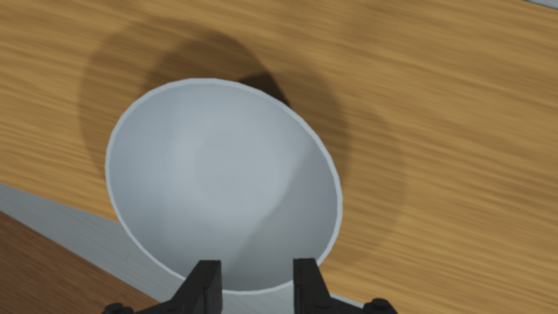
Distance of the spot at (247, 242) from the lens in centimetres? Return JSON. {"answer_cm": 30.6}
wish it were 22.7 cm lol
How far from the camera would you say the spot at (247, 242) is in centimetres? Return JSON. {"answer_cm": 30.6}
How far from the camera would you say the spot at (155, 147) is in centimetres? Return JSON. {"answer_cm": 28.2}
